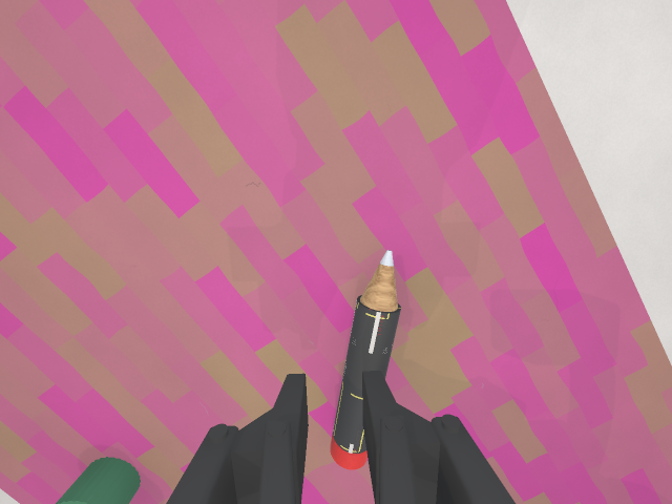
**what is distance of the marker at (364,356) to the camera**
The range from the camera to the marker at (364,356) is 4.2 inches.

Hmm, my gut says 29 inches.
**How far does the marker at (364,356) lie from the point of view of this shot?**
Measured from the camera, the marker at (364,356) is 4.2 inches away.

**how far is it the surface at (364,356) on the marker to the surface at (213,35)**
The surface at (364,356) on the marker and the surface at (213,35) are 5.2 inches apart.

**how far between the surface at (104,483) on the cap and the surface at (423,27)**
The 3D distance between the surface at (104,483) on the cap and the surface at (423,27) comes to 9.4 inches.

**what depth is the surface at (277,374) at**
The surface at (277,374) sits 5 inches from the camera.

